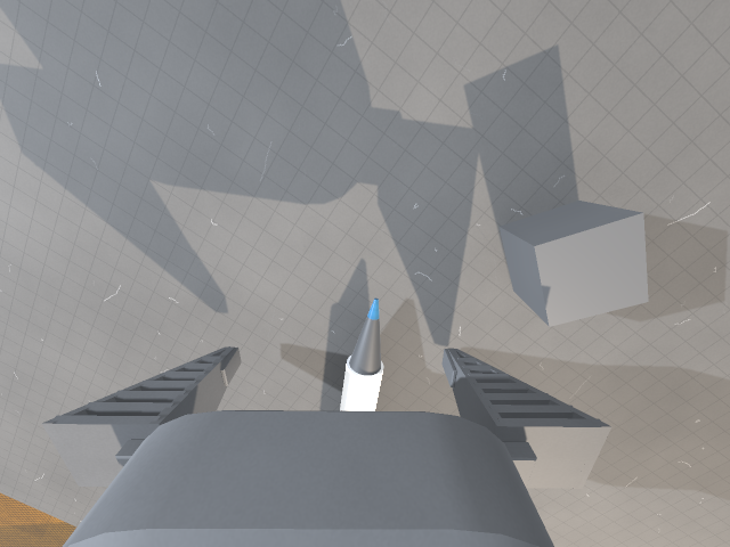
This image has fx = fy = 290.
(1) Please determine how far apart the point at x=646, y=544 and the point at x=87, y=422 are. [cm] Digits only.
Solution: 31.1
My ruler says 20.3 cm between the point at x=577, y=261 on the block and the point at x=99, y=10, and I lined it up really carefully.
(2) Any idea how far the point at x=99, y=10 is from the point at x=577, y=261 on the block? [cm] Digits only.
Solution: 20.3
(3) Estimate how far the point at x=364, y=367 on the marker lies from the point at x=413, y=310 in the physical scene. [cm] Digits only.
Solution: 3.8
